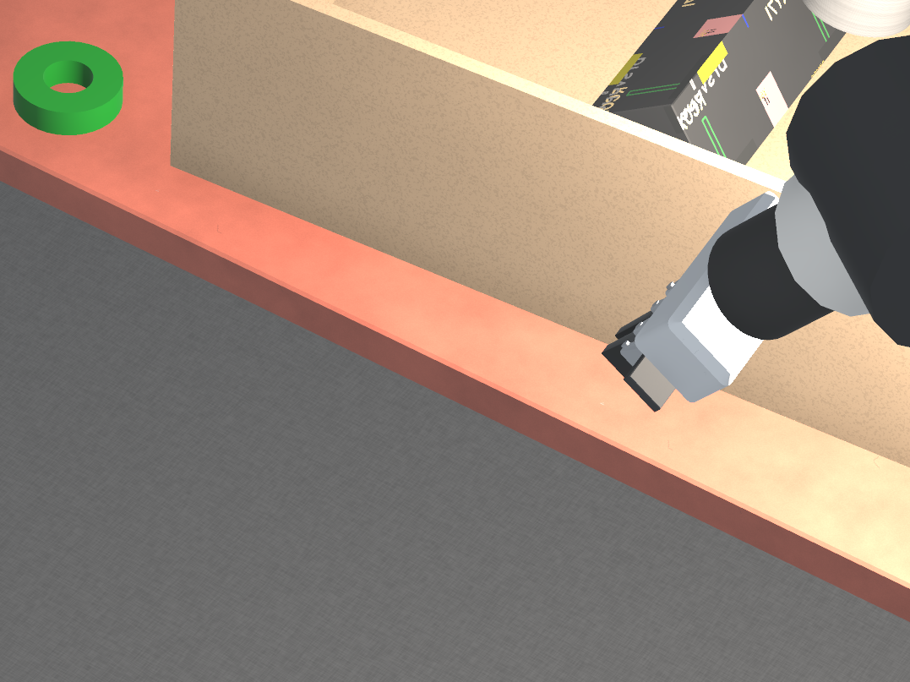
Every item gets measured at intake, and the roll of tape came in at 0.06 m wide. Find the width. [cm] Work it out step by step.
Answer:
Real span = 6.0 cm (from the question)
So the width is 6.0 cm.
